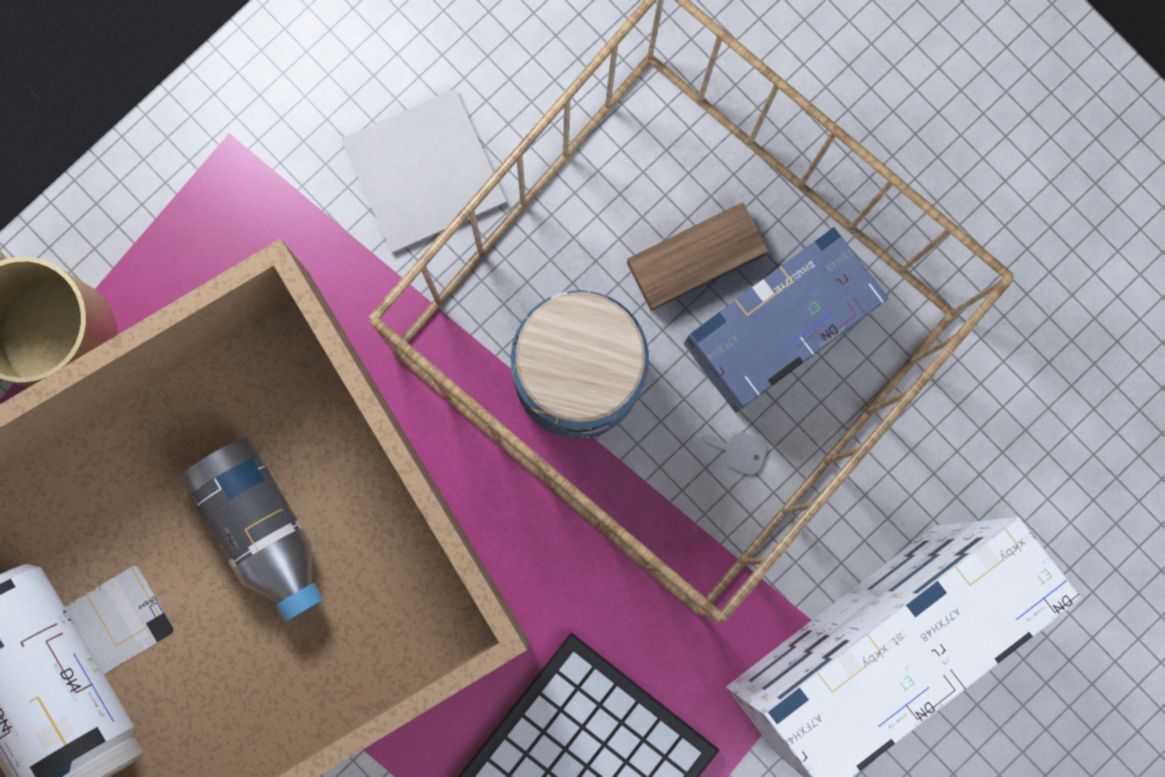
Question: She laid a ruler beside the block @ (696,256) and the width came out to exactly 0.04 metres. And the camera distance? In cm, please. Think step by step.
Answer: Physical size: about 4.0 cm (as stated)
Edges: (684, 231), (709, 281)
Size in the image = sqrt((709 - 684)^2 + (281 - 231)^2) = 56 px
Focal length: about 2350 px
Distance from the camera = focal length * physical size / size in the image = 2350 * 4.0 / 56 = 167.9 cm
